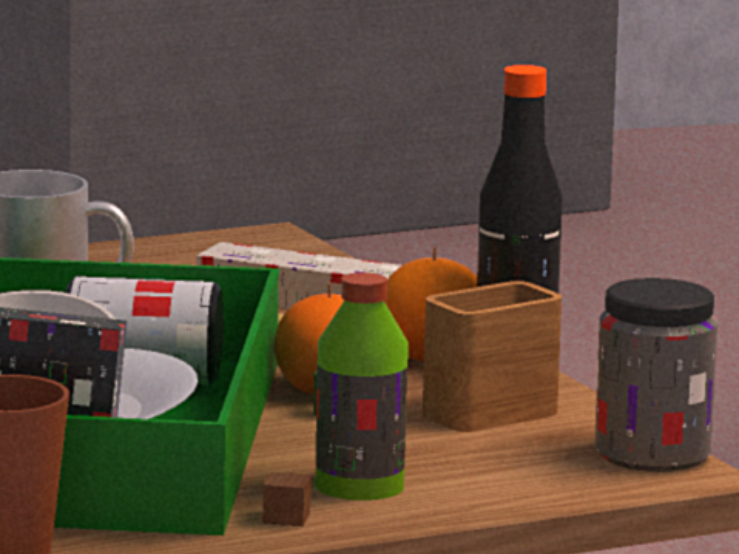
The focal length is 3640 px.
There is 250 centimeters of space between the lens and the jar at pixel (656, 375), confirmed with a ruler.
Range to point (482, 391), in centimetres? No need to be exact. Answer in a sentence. The depth is 260 centimeters.
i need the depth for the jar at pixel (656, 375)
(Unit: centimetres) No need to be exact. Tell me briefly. From what you told me, 250 centimeters.
